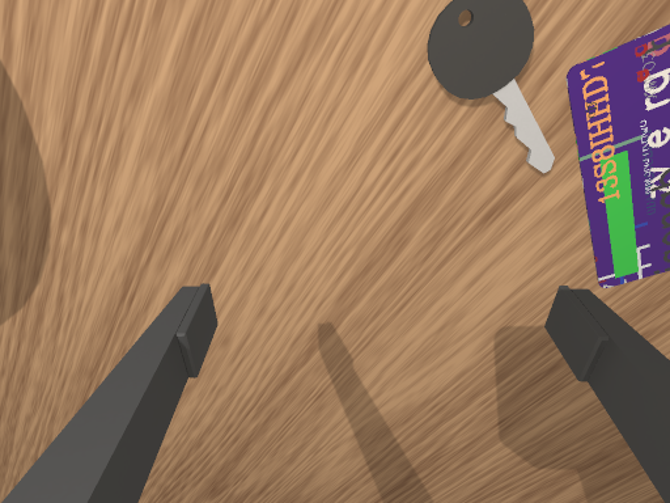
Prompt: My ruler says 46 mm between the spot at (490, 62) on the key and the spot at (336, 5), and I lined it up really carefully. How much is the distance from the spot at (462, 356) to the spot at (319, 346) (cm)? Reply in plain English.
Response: It comes to 6.5 cm.

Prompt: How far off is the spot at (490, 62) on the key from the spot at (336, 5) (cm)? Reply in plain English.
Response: 4.6 cm

